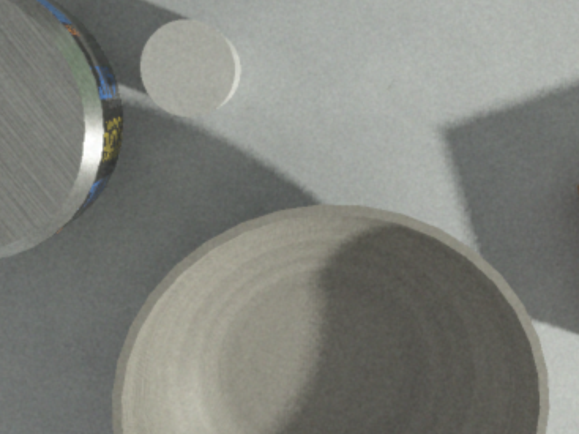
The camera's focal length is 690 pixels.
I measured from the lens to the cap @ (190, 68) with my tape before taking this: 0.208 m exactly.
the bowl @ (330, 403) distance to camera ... 0.257 m.
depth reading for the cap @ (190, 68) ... 0.208 m.
